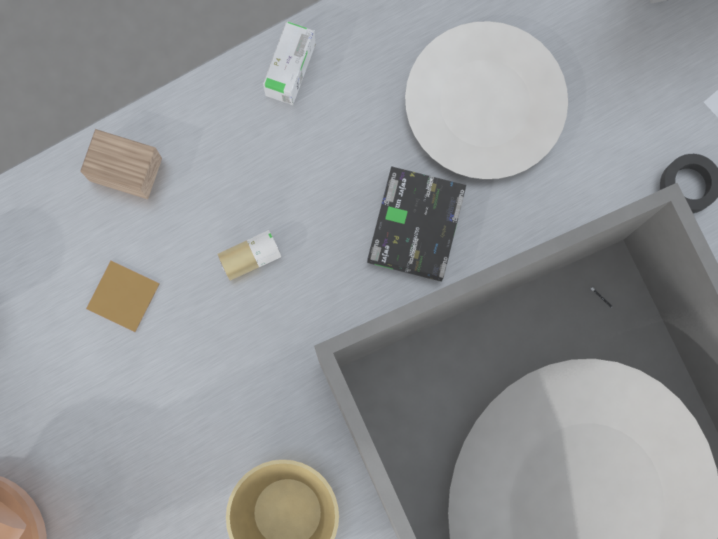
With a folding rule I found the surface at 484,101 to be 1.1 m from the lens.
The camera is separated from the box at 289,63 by 1.069 m.
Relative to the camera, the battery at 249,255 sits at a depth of 1.056 m.
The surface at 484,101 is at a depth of 1.1 m.
